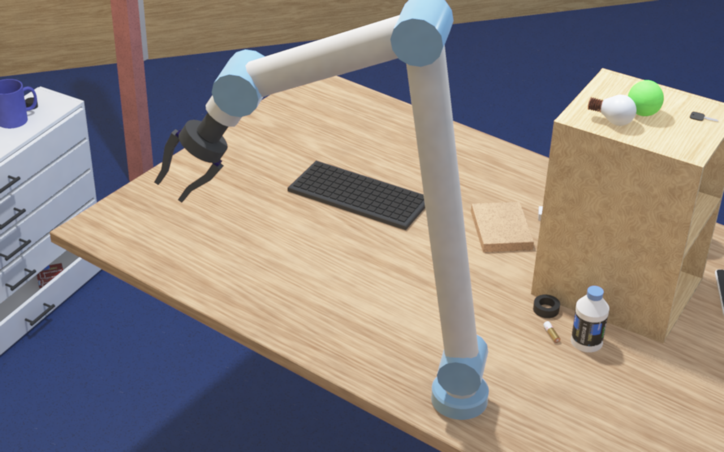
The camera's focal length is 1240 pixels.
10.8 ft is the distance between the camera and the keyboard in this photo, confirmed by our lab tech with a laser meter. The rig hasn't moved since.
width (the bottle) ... 0.2 ft
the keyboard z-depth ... 10.8 ft
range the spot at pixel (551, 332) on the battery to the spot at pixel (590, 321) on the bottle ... 0.4 ft
